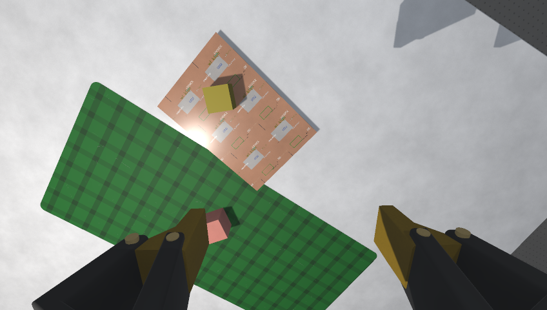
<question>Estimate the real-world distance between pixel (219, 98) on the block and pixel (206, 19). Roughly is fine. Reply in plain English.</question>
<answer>The 3D distance between pixel (219, 98) on the block and pixel (206, 19) comes to 12 centimeters.</answer>
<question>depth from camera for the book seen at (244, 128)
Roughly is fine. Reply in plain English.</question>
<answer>The distance between the lens and the book seen at (244, 128) is 37 centimeters.</answer>
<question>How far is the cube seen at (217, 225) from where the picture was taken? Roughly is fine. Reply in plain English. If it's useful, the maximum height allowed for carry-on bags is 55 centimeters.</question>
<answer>The camera depth at the cube seen at (217, 225) is 39 centimeters.</answer>
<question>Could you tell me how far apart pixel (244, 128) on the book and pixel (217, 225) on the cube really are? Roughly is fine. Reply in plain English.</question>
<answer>Straight-line distance, pixel (244, 128) on the book to pixel (217, 225) on the cube: 17 centimeters.</answer>
